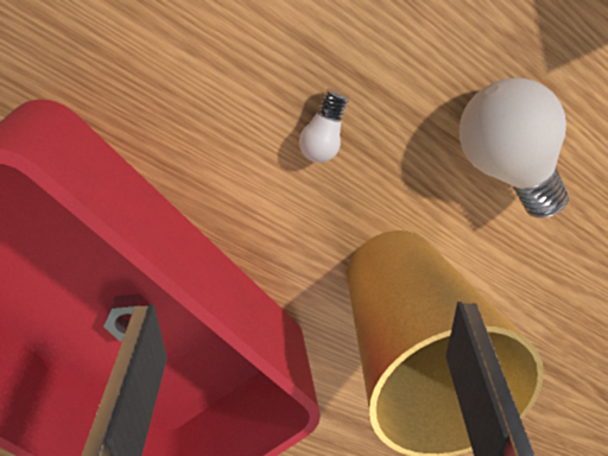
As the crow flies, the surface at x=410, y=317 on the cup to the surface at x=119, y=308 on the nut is 7 in.
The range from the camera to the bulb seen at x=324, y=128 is 11 in.
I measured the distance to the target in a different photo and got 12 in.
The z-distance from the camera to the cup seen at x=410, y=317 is 10 in.
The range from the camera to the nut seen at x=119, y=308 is 13 in.
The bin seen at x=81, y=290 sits 13 in from the camera.
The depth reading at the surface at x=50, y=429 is 13 in.
